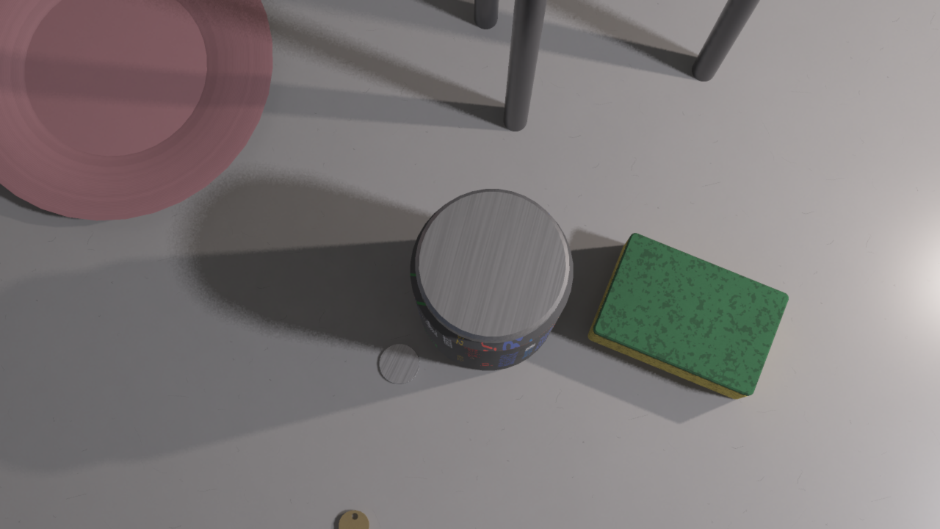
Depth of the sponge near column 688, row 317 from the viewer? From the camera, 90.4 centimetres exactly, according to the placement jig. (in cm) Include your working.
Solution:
Distance ≈ 90.4 cm (your figure)
There's nothing to calculate: the depth is 90.4 cm.
